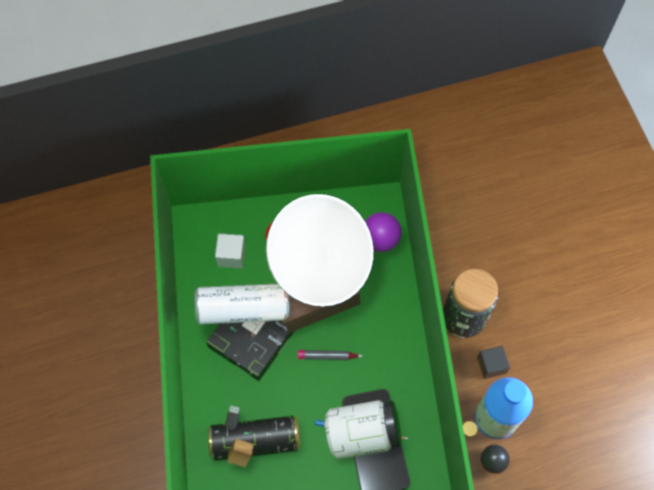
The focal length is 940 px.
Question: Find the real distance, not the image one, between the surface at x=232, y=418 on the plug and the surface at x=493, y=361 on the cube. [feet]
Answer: 1.3 ft

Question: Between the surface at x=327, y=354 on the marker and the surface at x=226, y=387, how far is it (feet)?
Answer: 0.5 ft

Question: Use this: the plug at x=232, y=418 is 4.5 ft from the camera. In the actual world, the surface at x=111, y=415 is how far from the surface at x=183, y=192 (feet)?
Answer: 1.2 ft

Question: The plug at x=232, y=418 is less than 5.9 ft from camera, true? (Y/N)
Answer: Y

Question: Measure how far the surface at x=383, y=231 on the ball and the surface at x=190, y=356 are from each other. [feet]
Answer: 1.2 ft

